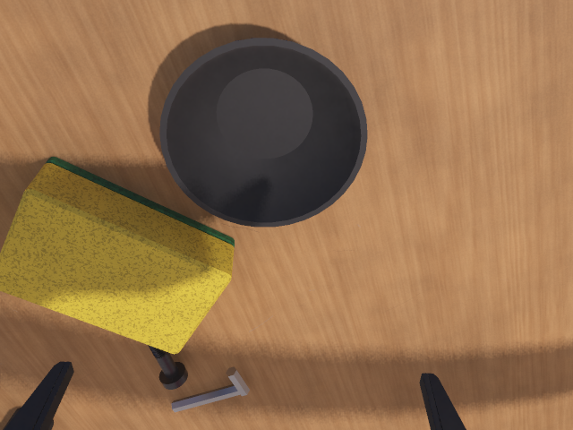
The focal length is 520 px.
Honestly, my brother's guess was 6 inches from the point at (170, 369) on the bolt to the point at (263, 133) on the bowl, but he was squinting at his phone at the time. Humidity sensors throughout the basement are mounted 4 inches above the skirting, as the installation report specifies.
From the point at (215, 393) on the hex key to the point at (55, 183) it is 8 inches.
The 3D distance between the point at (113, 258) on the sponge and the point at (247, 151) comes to 4 inches.
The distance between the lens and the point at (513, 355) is 15 inches.
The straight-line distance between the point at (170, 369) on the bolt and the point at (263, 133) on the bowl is 7 inches.
